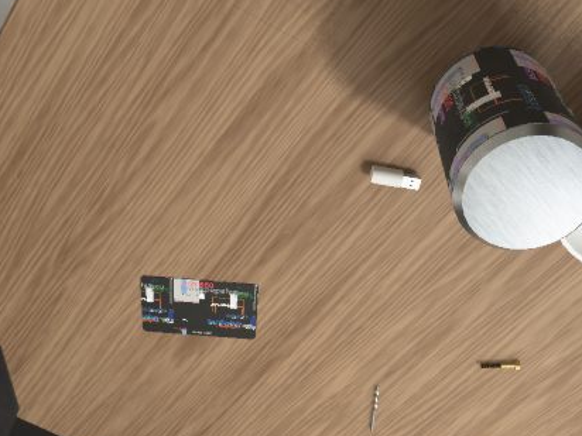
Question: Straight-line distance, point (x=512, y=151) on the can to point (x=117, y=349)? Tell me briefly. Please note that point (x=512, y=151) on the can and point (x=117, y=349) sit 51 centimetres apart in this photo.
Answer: I get 51 centimetres.

